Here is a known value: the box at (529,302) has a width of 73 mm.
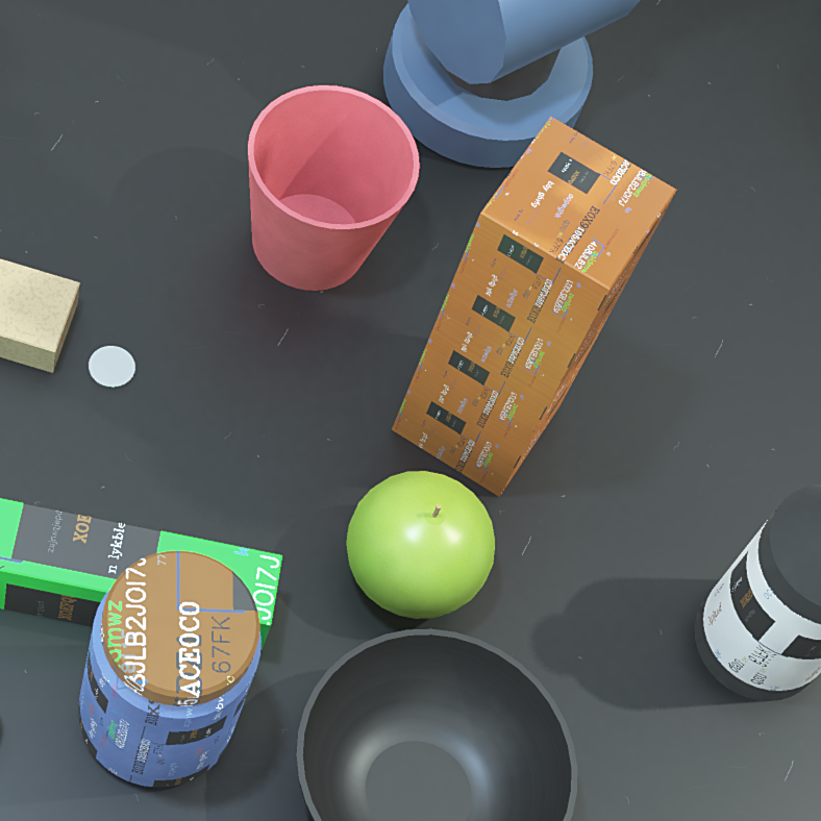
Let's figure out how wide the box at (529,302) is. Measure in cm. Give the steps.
Physical span ≈ 7.3 cm (your figure)
No estimate is needed, so the answer is 7.3 cm.
